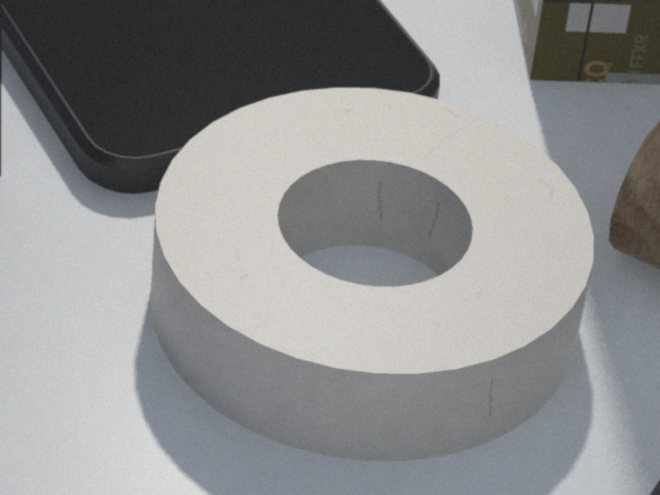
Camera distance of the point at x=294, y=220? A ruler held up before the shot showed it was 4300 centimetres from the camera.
About 43.1 centimetres, going by the photo. Is 4300 centimetres a typo?
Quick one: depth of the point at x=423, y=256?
43.9 centimetres
